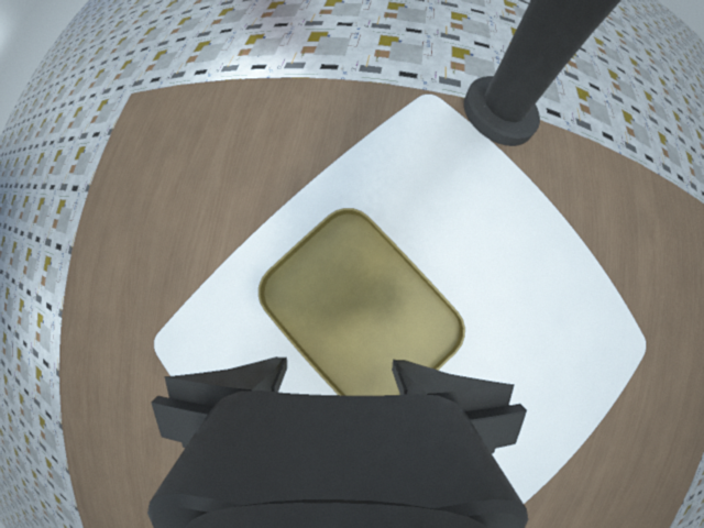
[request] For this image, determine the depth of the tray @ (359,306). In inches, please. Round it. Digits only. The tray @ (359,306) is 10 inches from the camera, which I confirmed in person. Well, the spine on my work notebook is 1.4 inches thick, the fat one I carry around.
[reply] 10
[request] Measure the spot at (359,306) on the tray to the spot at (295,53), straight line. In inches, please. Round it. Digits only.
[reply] 52
